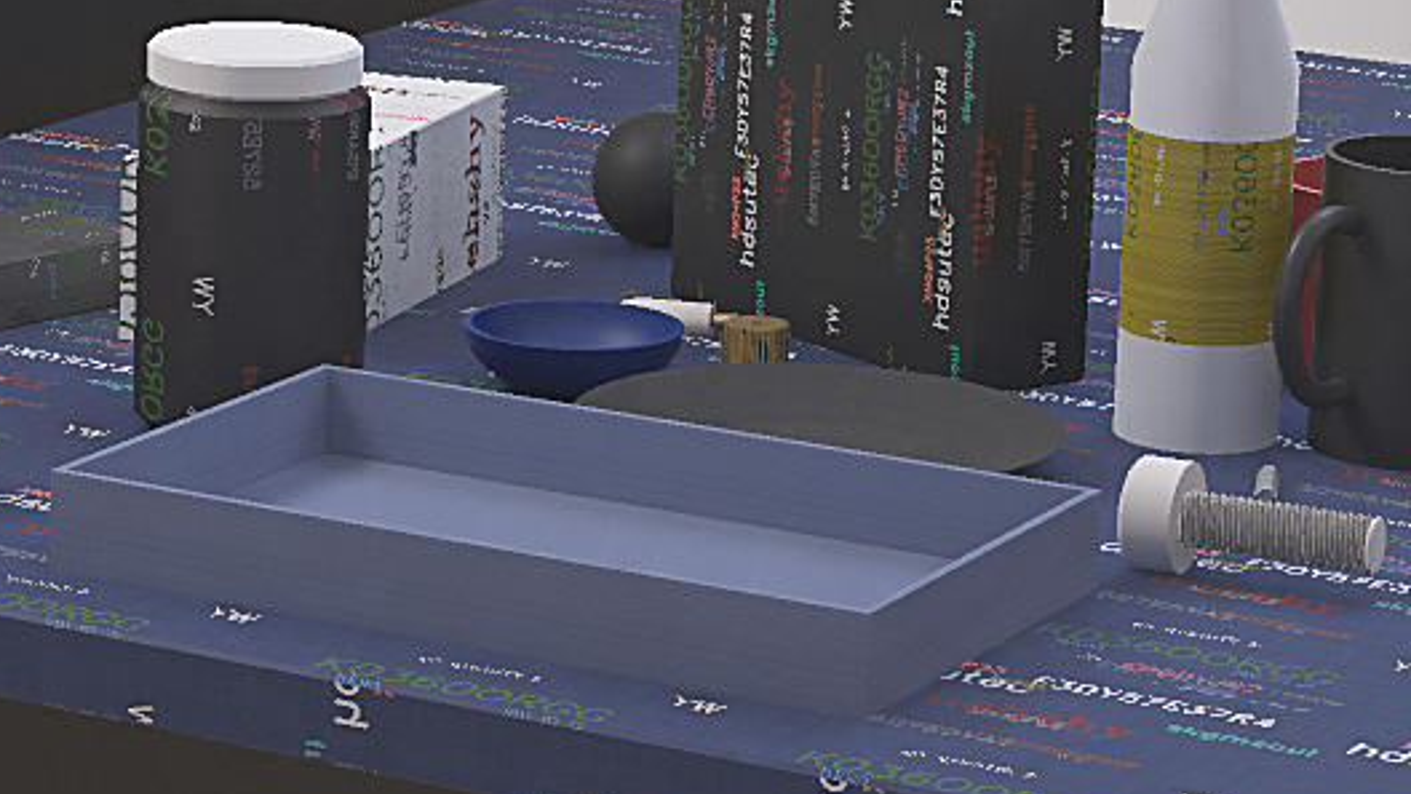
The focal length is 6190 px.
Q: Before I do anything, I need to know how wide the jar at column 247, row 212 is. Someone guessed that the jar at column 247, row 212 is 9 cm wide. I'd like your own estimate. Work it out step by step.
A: Distance ≈ 221.0 cm
Endpoints: (138, 224), (368, 228)
Size in the image = √((368 - 138)² + (228 - 224)²) = 230 px
Physical size = distance · size in the image / focal length = 221.0 · 230 / 6190 = 8.2 cm
